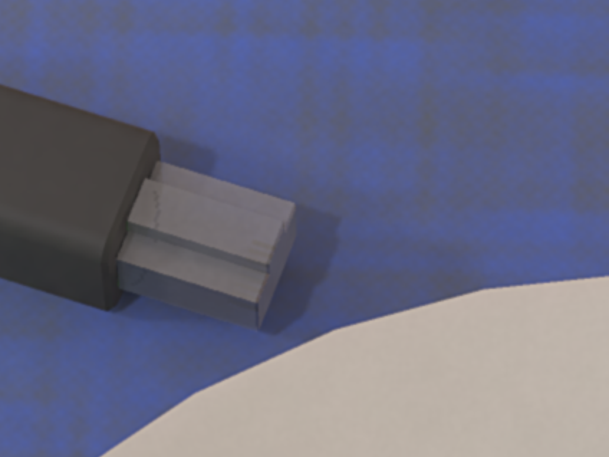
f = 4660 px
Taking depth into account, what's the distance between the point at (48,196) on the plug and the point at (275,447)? Roughly 0.037 metres
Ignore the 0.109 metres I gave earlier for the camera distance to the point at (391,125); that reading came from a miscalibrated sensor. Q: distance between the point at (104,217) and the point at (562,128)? Roughly 0.051 metres
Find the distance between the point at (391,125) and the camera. Roughly 0.48 metres
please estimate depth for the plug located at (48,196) Roughly 0.46 metres
